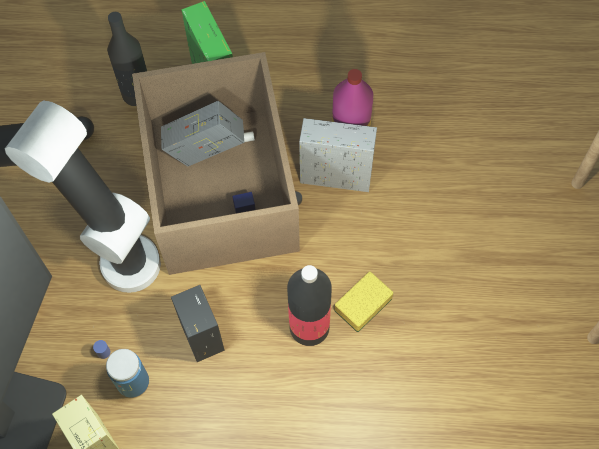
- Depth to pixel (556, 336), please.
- Close to 206 cm.
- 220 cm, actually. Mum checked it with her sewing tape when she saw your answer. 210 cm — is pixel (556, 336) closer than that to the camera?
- no
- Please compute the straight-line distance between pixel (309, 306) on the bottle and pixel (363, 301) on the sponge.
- It comes to 26 cm.
